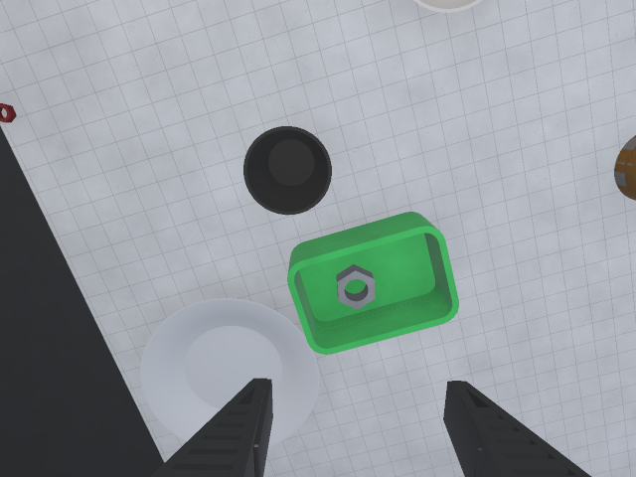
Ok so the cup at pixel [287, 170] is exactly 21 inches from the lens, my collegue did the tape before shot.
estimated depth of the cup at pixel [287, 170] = 21 inches
